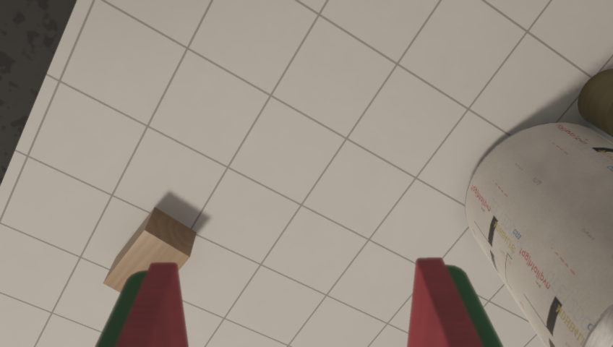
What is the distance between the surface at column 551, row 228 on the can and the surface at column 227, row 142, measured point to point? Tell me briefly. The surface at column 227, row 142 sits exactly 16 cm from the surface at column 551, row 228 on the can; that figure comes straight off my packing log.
Straight line: 16 cm.
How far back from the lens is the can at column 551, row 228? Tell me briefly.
The depth is 21.1 cm.
